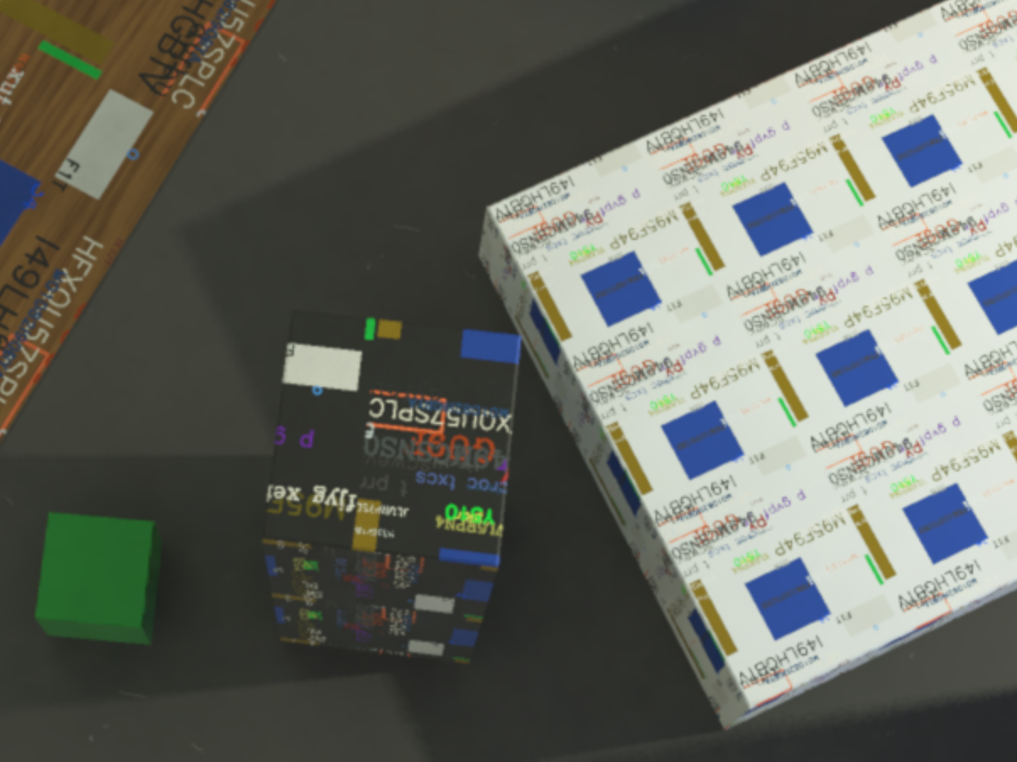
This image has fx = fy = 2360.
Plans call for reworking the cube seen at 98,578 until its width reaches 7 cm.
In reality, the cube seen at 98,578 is 4 cm wide.
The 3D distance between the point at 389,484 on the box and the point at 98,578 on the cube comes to 18 cm.
